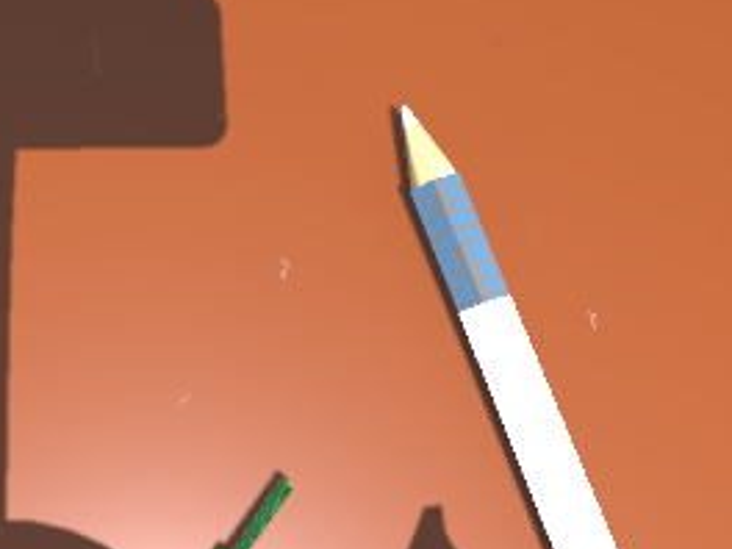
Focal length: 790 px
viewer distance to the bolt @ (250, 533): 12.7cm
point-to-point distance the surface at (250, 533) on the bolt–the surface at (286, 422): 2cm
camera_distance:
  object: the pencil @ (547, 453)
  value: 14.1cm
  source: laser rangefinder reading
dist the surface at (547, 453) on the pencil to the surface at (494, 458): 1cm
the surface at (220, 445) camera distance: 13.2cm
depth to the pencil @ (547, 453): 14.1cm
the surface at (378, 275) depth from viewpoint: 15cm
